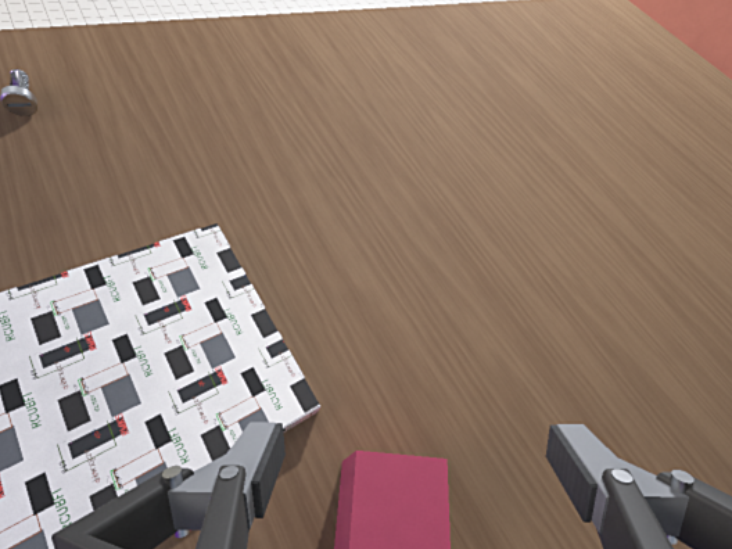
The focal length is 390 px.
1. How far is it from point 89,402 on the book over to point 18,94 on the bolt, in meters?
0.268
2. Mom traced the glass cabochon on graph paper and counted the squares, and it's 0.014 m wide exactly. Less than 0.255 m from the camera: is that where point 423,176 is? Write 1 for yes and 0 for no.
0
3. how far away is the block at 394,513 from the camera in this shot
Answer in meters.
0.192
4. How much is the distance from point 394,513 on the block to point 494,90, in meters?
0.509
